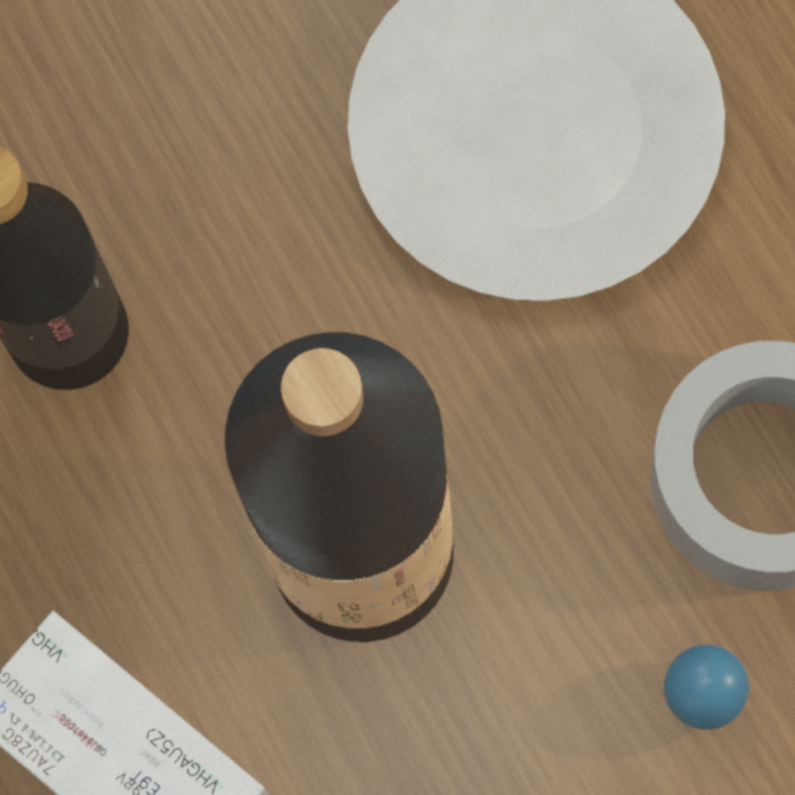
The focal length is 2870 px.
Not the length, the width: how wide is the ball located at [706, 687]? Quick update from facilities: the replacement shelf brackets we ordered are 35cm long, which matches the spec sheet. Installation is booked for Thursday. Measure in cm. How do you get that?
Distance from the camera ~ 133.3 cm
Endpoints: (664, 687), (747, 687)
Span in the image = 747 - 664 = 83 px
Real span = distance from the camera * span in the image / focal length = 133.3 * 83 / 2870 = 3.9 cm
